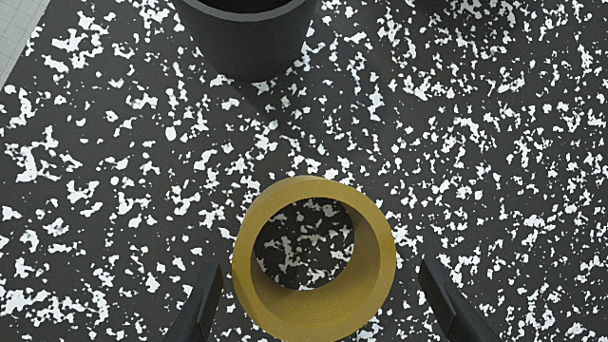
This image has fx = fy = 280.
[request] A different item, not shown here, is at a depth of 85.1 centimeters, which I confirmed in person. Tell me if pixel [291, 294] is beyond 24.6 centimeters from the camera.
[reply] No
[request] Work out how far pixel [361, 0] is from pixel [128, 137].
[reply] The distance from pixel [361, 0] to pixel [128, 137] is 19.2 centimeters.
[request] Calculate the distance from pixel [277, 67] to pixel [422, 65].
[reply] The straight-line distance between pixel [277, 67] and pixel [422, 65] is 11.5 centimeters.
